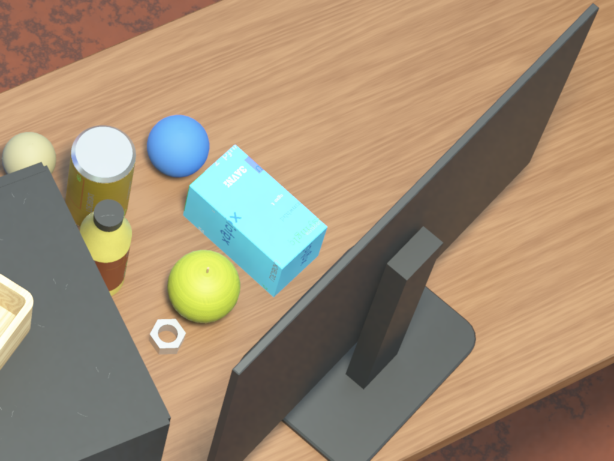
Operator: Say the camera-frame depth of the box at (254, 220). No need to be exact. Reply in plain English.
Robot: Estimated at 2.8 metres.
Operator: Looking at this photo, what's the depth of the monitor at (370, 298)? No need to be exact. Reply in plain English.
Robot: Around 2.6 metres.
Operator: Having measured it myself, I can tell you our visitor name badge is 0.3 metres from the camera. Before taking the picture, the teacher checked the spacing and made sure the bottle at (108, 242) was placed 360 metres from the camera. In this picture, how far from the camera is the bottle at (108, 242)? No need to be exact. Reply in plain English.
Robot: 360 metres can't be right. It looks like about 2.7 metres.
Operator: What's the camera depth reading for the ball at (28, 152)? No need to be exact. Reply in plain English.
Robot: The camera is 2.8 metres from the ball at (28, 152).
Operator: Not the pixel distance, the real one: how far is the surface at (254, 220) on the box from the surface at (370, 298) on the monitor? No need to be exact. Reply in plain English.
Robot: Around 0.2 metres.
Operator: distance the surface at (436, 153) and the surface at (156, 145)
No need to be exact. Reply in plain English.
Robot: The distance is about 0.3 metres.
